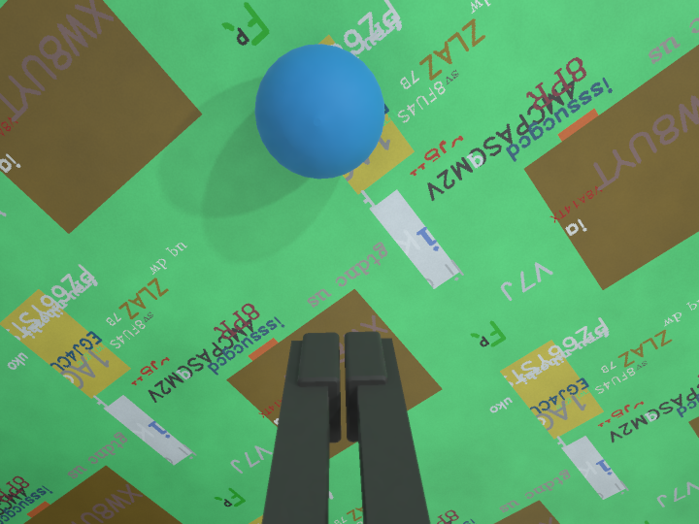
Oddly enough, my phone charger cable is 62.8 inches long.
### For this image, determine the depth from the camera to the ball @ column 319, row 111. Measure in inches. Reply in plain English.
The distance from the camera to the ball @ column 319, row 111 is 6.4 inches.

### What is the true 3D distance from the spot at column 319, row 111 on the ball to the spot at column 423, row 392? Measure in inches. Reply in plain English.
The vector from the spot at column 319, row 111 on the ball to the spot at column 423, row 392 has a length of 6.6 inches.

